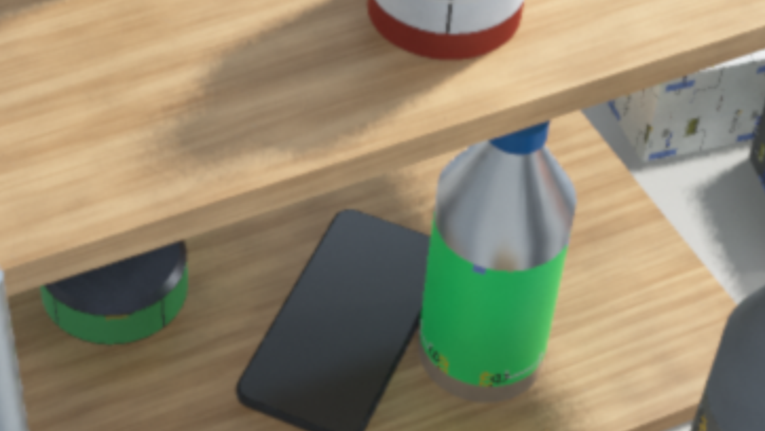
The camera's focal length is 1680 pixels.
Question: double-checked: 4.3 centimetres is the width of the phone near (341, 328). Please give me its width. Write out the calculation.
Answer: True size = 4.3 cm (given)
No estimate is needed, so the answer is 4.3 cm.
